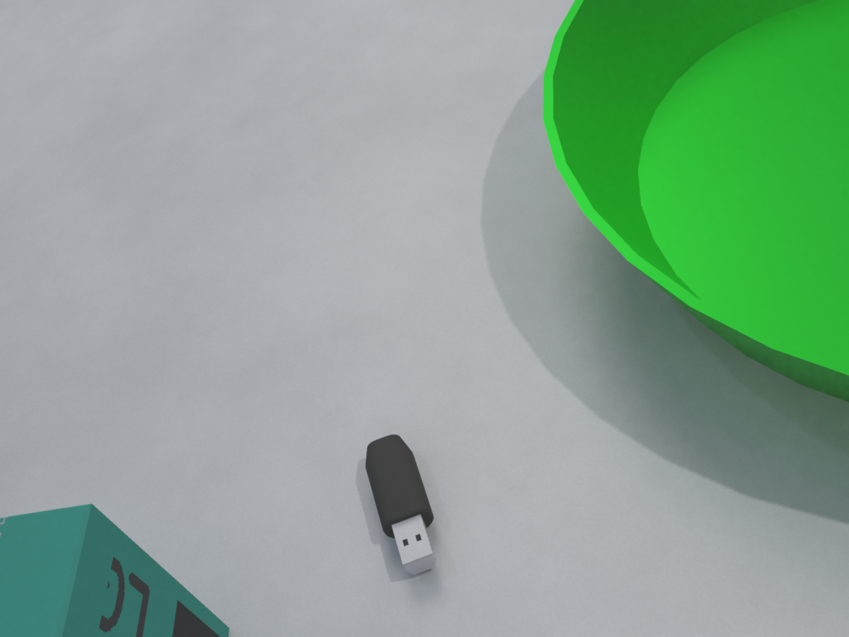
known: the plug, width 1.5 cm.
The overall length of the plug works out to 4.3 cm.
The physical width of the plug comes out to 1.5 cm.
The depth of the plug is 25.6 cm.
